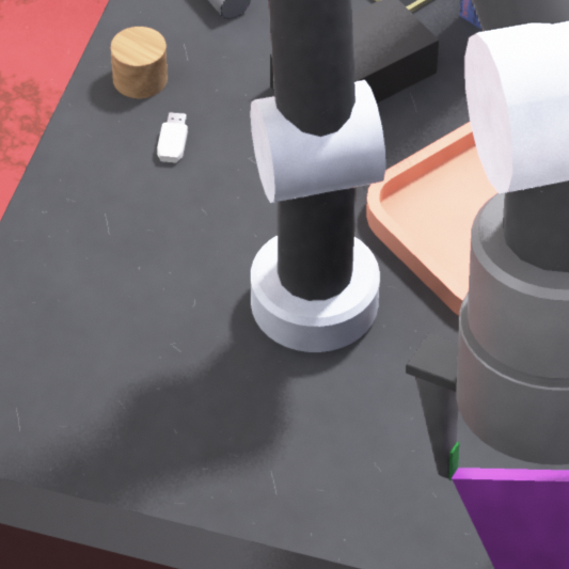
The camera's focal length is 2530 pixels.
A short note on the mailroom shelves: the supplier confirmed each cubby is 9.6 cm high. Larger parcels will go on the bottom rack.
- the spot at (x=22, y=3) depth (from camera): 290.1 cm
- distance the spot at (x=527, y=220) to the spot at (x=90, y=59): 83.9 cm
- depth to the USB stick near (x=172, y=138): 173.5 cm
